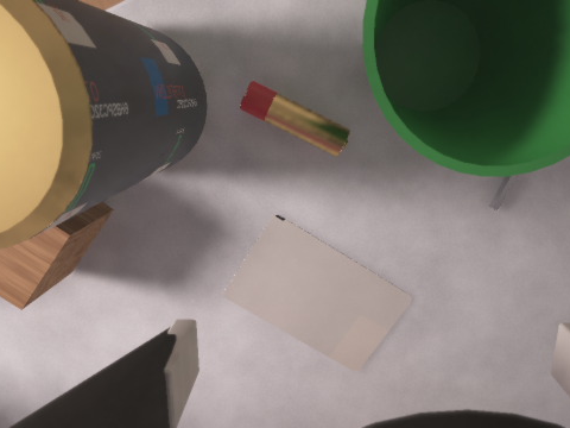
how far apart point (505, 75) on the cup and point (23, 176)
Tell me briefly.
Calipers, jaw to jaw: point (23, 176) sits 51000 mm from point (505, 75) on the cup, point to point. That 51000 mm doesn't fit this picture. I'd estimate 170 mm.
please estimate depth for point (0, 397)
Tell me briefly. Maybe 267 mm.
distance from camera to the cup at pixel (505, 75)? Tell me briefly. 177 mm from the camera.
